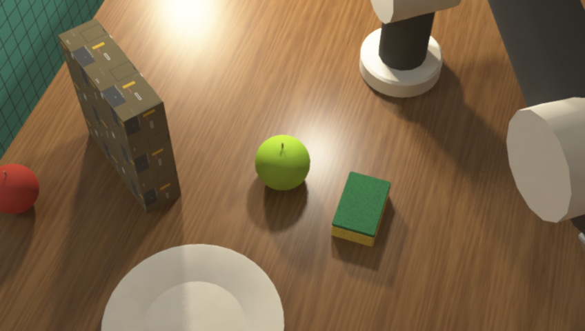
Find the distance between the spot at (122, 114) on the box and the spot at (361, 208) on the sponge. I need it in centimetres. About 34.2 cm.
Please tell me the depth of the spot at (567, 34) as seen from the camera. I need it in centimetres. About 67.8 cm.
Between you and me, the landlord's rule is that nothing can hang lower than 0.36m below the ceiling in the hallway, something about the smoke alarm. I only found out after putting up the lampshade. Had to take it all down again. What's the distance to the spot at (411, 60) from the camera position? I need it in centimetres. About 120.6 cm.
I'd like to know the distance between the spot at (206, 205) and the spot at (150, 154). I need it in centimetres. About 13.5 cm.
